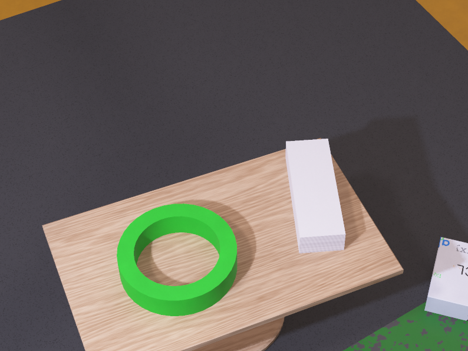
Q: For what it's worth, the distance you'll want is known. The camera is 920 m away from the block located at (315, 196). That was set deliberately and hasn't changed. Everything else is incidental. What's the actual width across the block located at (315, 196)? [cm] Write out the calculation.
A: 920 m can't be right, so I'll go by the picture.
Depth ≈ 92.0 cm
Edge pixels: (291, 199), (337, 192)
Size in pixels = √((337 − 291)² + (199 − 192)²) = 47 px
Focal length ≈ 990 px
Actual size = depth × size in pixels / focal length = 92.0 × 47 / 990 = 4.4 cm
